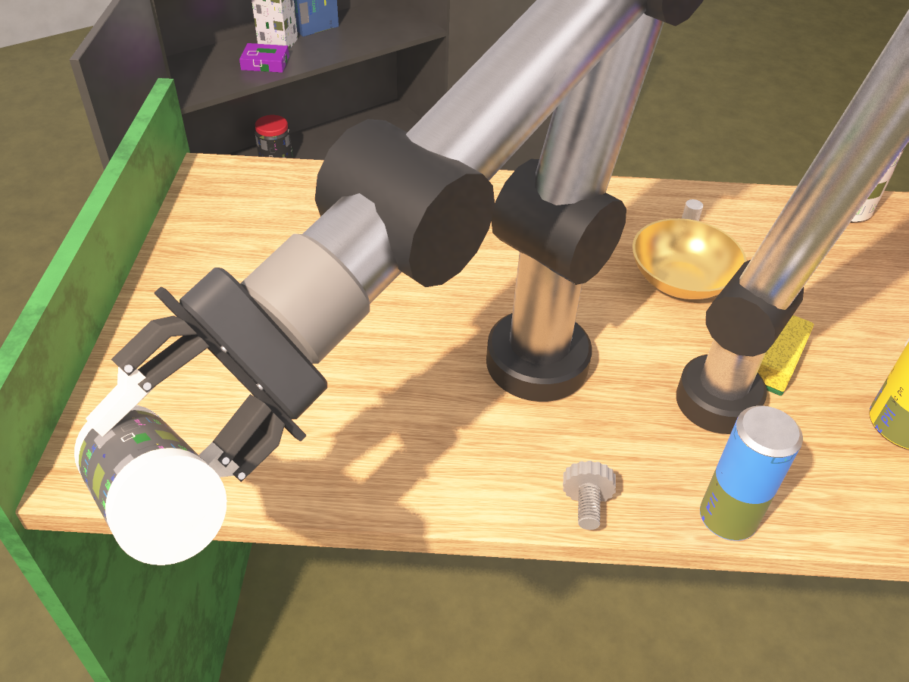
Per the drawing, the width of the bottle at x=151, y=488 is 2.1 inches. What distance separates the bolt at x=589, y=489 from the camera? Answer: About 27.9 inches.
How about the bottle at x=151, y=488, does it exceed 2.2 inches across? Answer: Nope.
